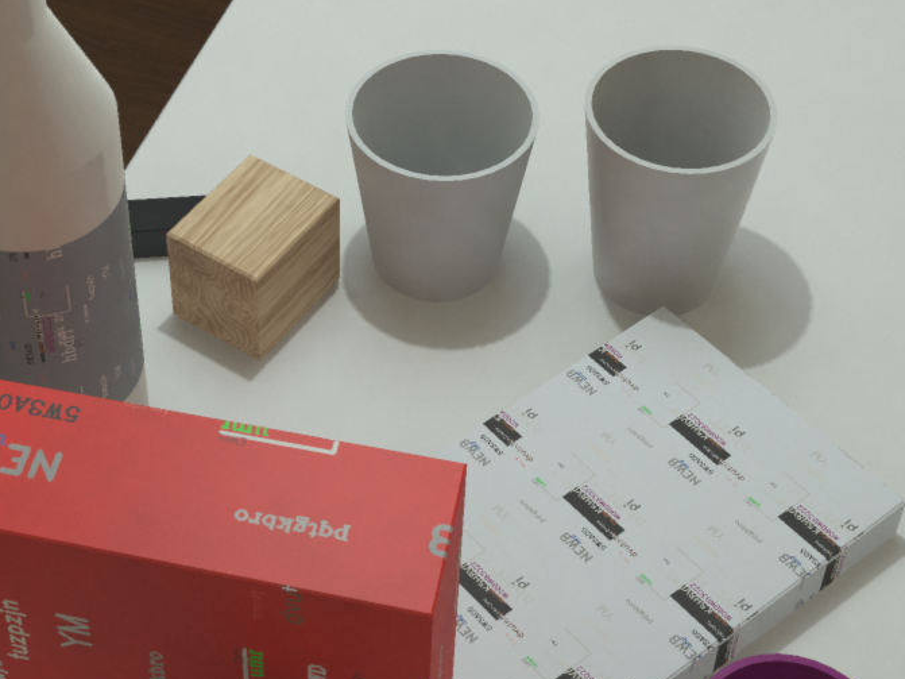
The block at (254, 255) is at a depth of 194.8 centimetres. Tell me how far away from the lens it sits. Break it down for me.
Distance: about 194.8 cm (given)
So the depth is 194.8 cm.
